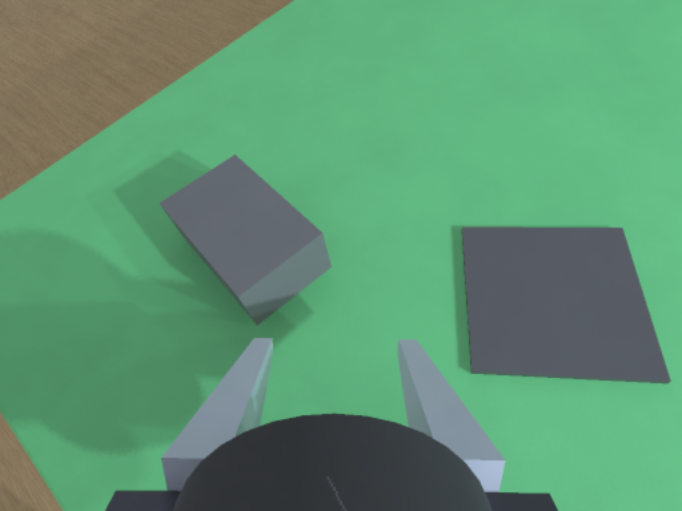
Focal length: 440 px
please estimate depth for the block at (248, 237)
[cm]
Its depth is about 20.3 cm.
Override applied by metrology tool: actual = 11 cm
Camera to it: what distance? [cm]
The answer is 11 cm.
